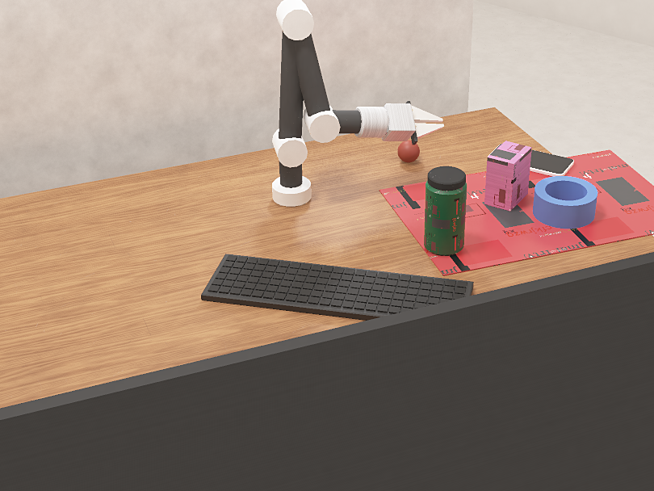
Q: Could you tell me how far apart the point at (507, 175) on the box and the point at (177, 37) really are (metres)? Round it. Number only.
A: 0.7
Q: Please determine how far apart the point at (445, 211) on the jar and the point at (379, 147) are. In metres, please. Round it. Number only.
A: 0.5
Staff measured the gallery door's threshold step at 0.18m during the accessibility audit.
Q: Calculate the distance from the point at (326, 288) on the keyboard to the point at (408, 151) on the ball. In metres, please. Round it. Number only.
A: 0.5
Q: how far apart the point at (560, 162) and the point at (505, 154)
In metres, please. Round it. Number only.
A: 0.2
